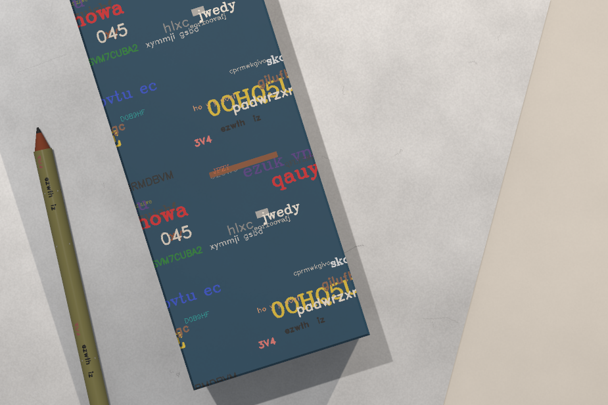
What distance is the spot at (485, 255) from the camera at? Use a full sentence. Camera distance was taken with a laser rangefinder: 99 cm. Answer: In camera coordinates, the spot at (485, 255) has a depth of 99 cm.
